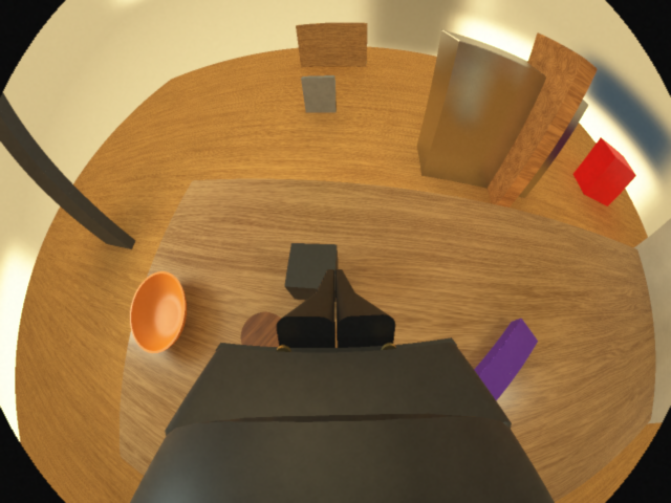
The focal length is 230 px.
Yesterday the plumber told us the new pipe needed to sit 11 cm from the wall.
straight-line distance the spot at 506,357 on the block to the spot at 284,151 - 158 cm
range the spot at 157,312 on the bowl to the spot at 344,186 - 33 cm
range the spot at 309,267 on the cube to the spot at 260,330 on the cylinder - 8 cm
